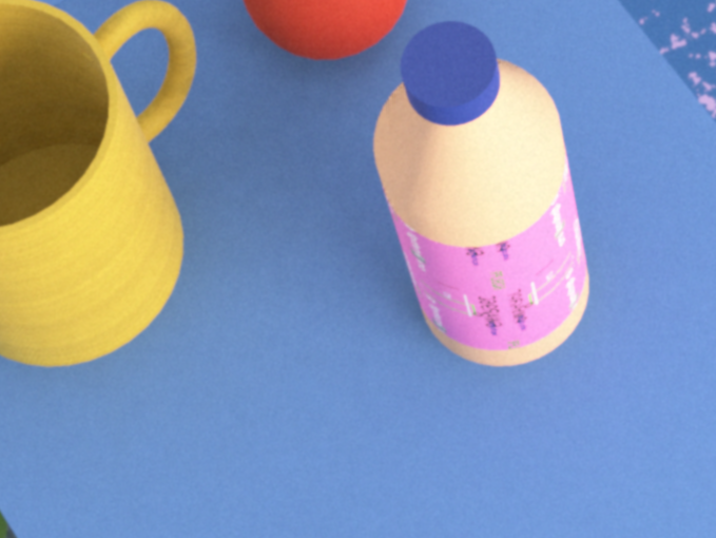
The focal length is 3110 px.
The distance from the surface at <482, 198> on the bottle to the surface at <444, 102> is 47 millimeters.
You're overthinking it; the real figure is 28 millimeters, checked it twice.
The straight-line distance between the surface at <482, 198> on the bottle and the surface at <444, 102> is 28 millimeters.
